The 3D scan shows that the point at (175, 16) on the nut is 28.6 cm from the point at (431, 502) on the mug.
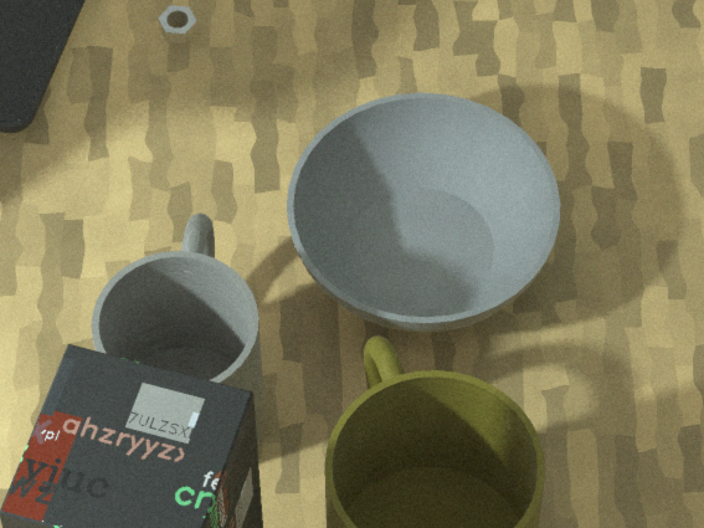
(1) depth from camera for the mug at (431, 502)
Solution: 115.3 cm.
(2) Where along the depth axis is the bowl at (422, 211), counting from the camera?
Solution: 123.1 cm.
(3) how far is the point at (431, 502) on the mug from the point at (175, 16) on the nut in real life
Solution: 28.6 cm.
